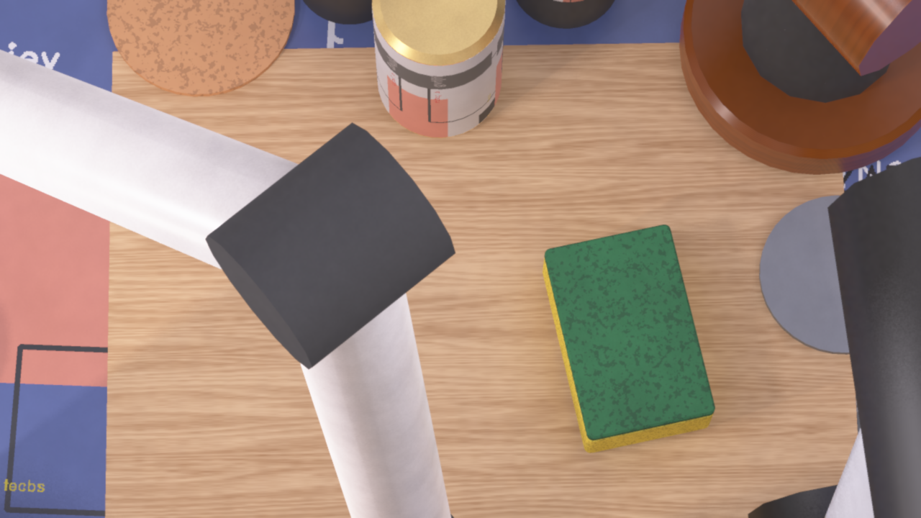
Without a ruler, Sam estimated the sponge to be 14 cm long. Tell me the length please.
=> The longest visible dimension of the sponge is 11 cm.
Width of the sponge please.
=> The sponge measures 7 cm across.
